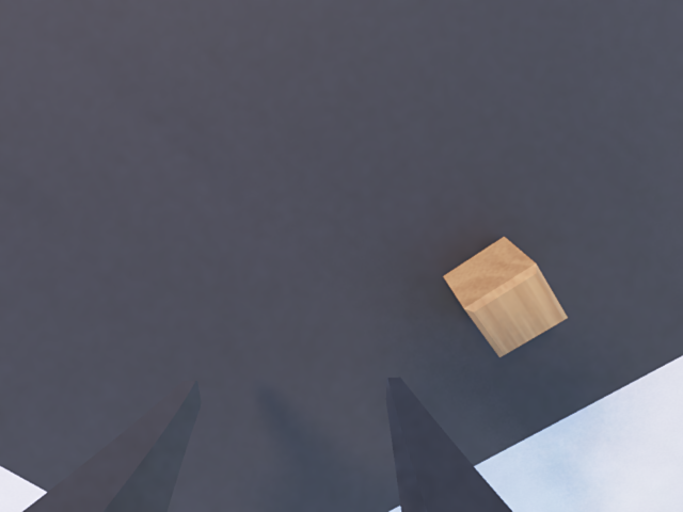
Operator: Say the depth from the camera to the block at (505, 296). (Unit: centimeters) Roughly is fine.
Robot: Approximately 10 centimeters.
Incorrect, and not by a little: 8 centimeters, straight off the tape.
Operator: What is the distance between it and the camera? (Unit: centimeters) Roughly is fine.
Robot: 8 centimeters.
